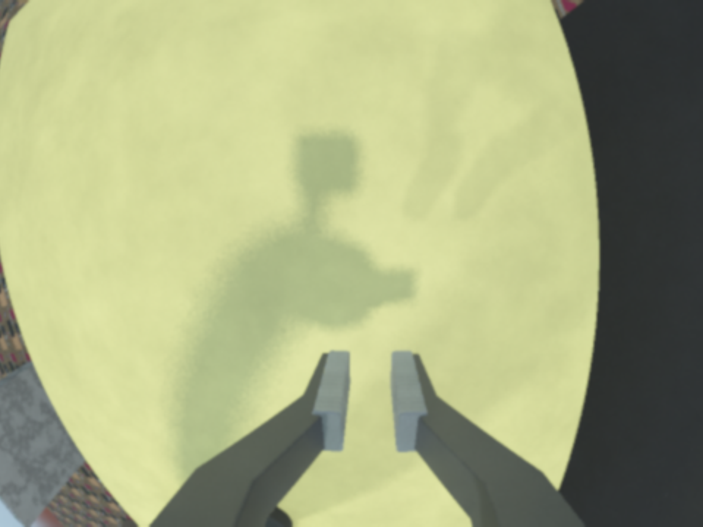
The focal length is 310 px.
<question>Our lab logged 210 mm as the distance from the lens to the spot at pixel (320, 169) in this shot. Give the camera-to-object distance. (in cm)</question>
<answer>21 cm</answer>
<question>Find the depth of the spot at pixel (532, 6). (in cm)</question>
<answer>About 17.4 cm</answer>
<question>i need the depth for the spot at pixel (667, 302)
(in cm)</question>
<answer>About 42 cm</answer>
